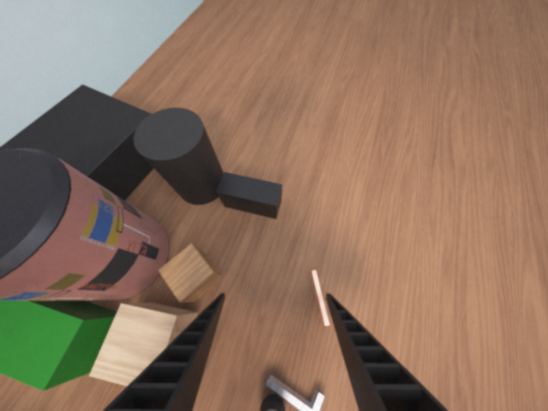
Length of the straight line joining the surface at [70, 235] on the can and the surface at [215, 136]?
Estimated: 0.181 m.
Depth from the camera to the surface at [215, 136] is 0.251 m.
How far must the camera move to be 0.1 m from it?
That would be 0.151 m.
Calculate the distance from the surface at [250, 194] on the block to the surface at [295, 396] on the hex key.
0.151 m
